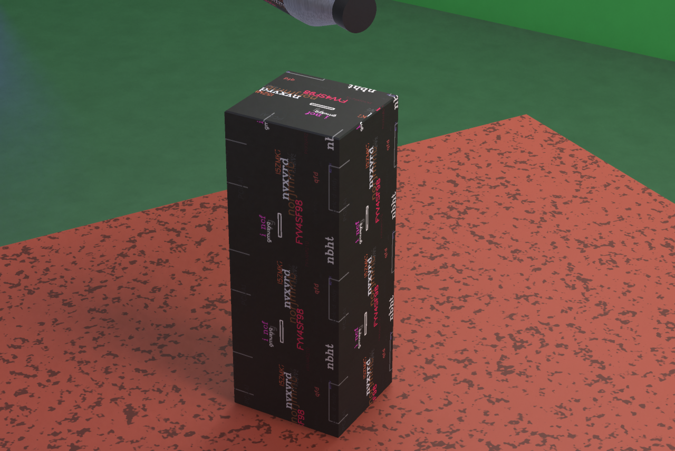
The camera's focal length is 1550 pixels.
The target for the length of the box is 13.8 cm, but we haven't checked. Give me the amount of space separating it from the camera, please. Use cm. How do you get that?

Physical size ≈ 21.0 cm
Endpoints: (304, 425), (312, 75)
Size in pixels = sqrt((312 - 304)^2 + (425 - 75)^2) = 350 px
Depth = focal length * physical size / size in pixels = 1550 * 21.0 / 350 = 93.0 cm
